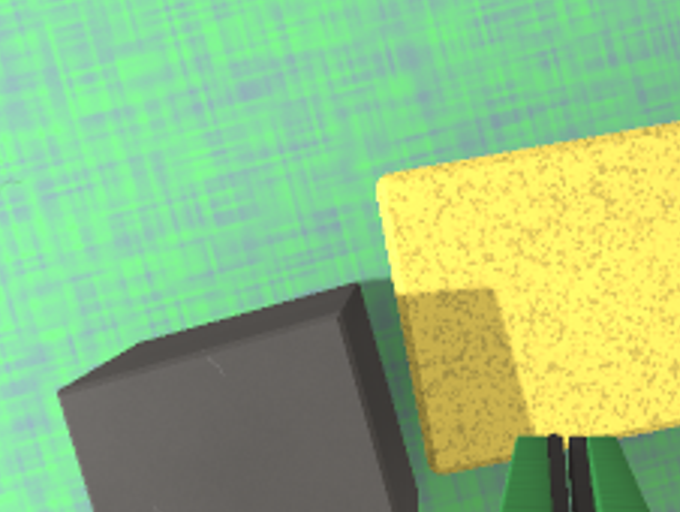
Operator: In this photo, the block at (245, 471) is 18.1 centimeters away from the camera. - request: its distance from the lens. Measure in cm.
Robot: 18.1 centimeters.
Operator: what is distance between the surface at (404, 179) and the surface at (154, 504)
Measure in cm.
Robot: 7.6 centimeters.
